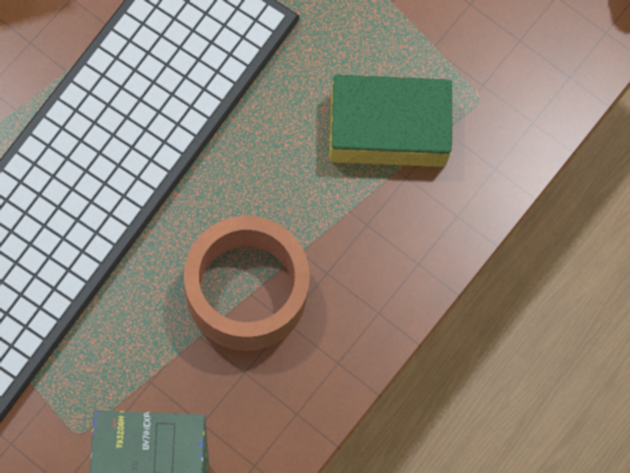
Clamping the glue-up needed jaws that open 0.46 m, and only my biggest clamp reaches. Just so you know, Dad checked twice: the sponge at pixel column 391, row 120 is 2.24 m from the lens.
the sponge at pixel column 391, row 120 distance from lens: 2.24 m
